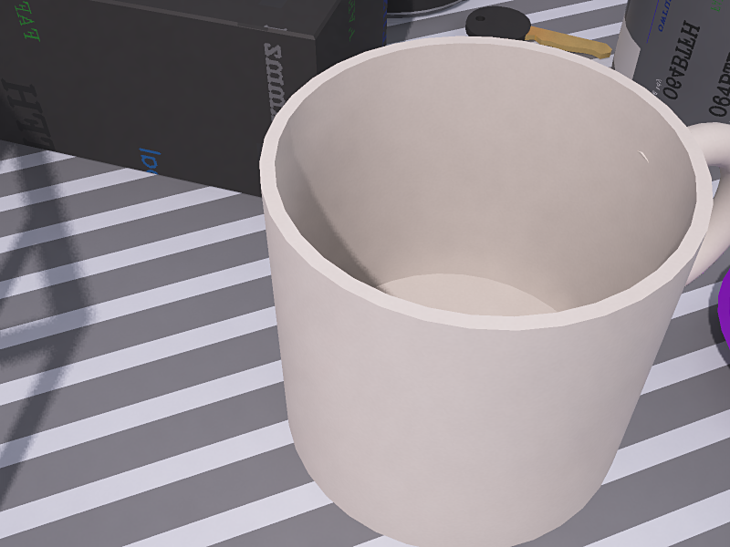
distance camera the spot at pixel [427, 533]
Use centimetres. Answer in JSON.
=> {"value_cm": 19.8}
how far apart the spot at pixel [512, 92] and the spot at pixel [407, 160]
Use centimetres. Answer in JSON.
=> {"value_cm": 3.2}
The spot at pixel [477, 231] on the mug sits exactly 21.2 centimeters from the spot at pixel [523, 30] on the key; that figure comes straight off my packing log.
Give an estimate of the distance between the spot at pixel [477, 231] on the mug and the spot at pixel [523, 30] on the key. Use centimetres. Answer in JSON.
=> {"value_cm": 21.2}
